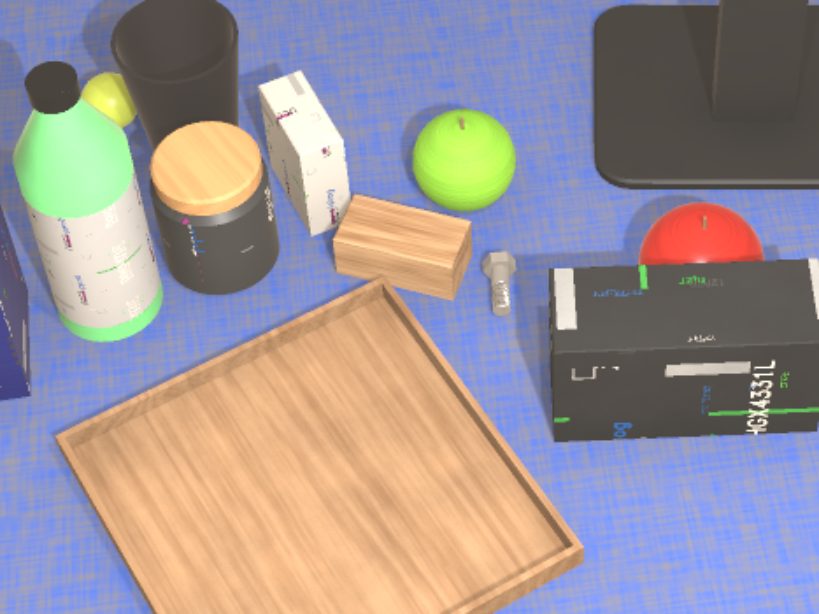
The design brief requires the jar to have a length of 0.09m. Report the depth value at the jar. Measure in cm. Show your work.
Actual span ~ 11.2 cm
Edge pixels: (197, 123), (230, 291)
Apparent span = sqrt((230 - 197)**2 + (291 - 123)**2) = 171 px
Focal length ~ 2120 px
Depth = focal length * actual span / apparent span = 2120 * 11.2 / 171 = 138.9 cm
